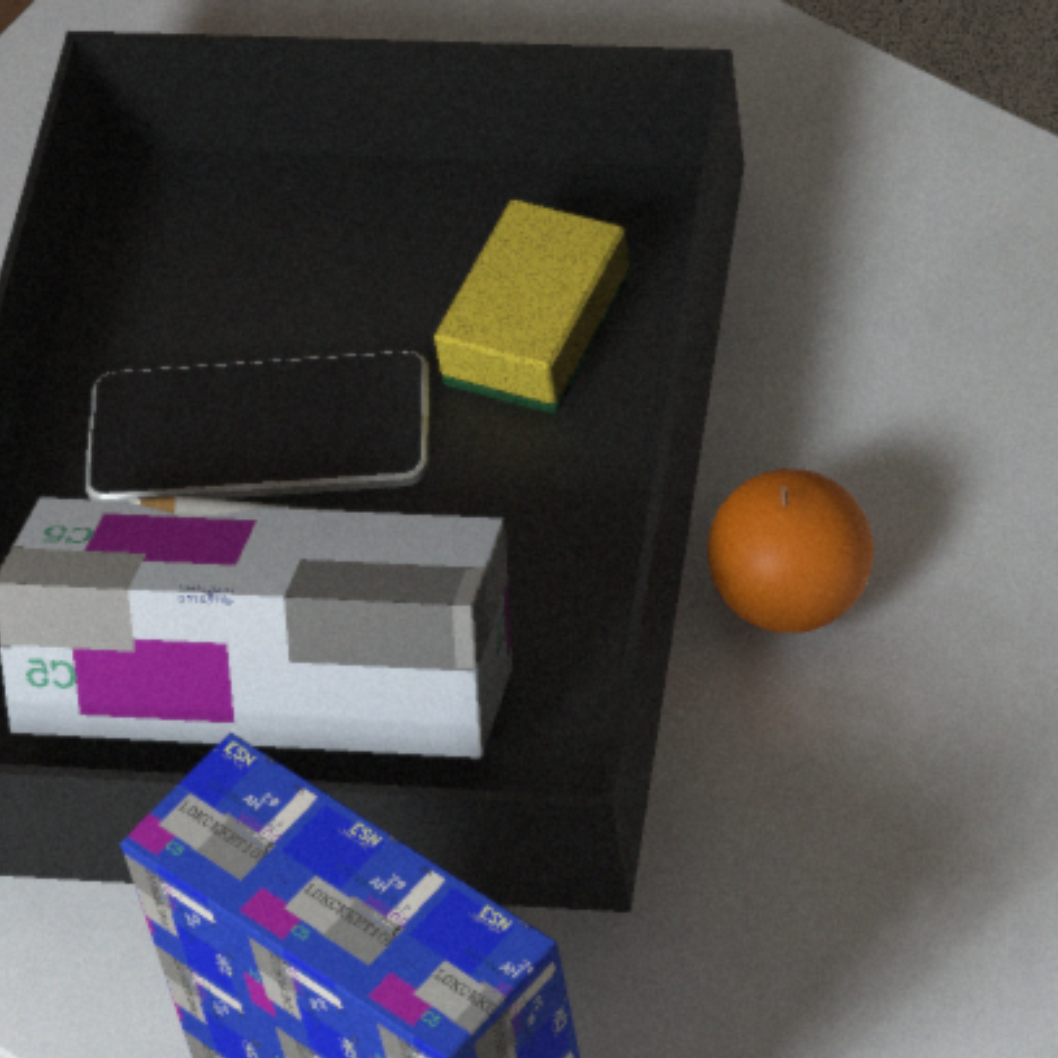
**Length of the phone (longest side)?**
about 15 centimeters

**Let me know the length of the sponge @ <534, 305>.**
about 9 centimeters

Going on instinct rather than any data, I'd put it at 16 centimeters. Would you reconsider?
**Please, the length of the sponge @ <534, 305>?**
about 9 centimeters

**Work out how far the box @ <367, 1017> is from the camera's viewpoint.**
about 151 centimeters

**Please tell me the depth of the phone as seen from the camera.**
about 193 centimeters

